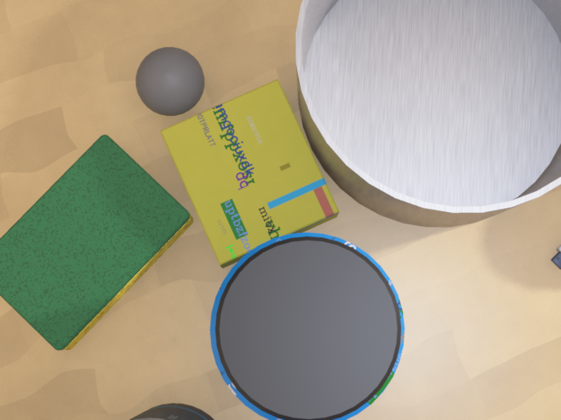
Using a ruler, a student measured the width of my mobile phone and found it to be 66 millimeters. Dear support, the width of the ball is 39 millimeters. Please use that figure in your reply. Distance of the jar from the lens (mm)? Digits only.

469

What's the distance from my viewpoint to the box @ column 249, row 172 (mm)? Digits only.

602

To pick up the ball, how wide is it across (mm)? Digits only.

39

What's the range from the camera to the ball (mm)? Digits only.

598

